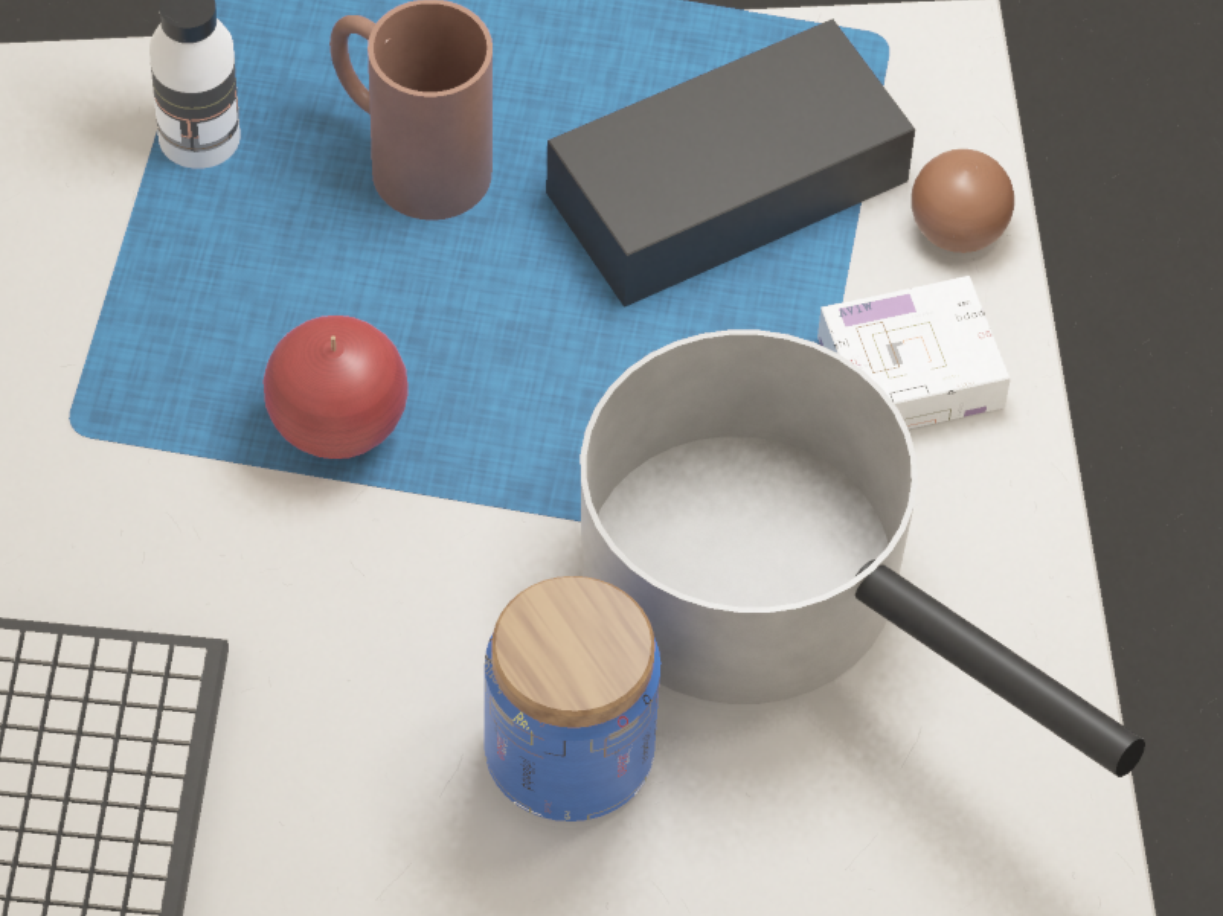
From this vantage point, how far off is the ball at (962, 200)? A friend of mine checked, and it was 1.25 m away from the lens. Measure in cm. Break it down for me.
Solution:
Distance ≈ 125.0 cm (your figure)
So the depth is 125.0 cm.
